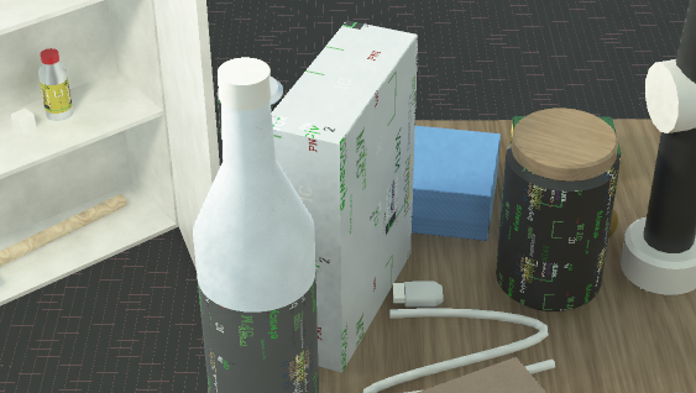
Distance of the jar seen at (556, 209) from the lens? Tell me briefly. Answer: Roughly 0.96 meters.
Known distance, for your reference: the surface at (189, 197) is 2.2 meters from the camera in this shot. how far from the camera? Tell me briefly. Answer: Depth: 2.2 meters.
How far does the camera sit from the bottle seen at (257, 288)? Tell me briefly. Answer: Depth: 0.805 meters.
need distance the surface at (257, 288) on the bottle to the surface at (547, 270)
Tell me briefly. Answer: Straight line: 0.292 meters.
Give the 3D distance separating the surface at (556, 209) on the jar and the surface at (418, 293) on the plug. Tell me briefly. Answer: I get 0.139 meters.
